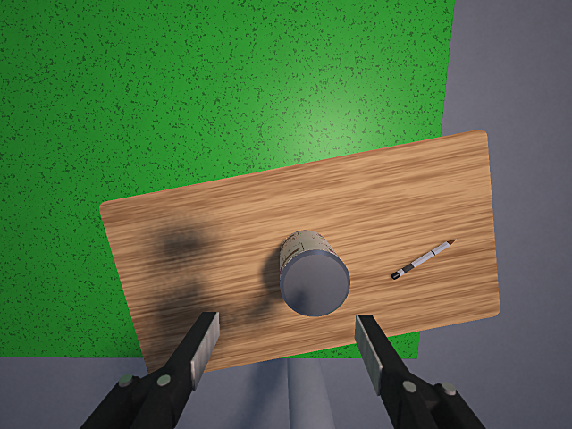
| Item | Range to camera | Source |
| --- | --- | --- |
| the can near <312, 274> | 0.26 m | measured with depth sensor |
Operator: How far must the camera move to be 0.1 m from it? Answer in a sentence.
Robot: It works out to 0.16 m.
